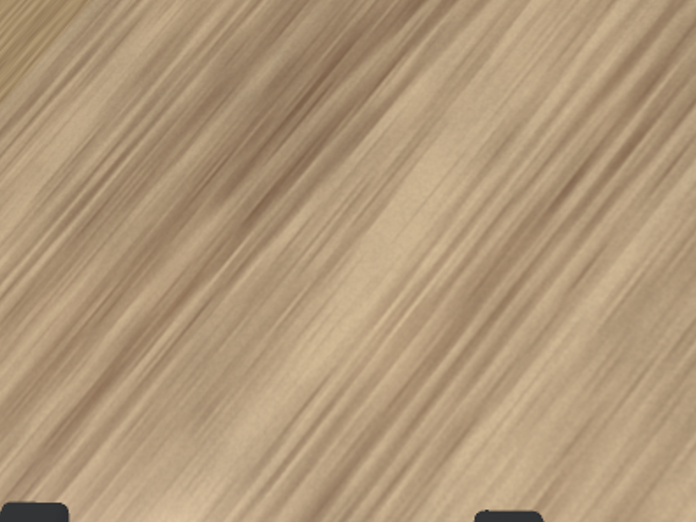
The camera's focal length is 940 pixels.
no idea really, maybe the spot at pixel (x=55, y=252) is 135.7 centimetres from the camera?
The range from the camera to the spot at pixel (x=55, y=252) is 18.8 centimetres.
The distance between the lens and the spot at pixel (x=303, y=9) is 19.3 centimetres.
